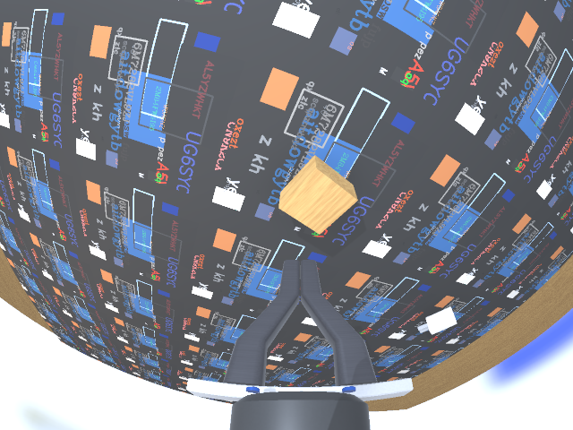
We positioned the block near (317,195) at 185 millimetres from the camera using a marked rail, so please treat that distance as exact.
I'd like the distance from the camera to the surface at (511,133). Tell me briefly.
161 millimetres.
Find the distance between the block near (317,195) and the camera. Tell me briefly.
185 millimetres, going by the figure you gave.
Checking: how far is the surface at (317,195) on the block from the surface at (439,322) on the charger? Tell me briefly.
Straight line: 272 millimetres.
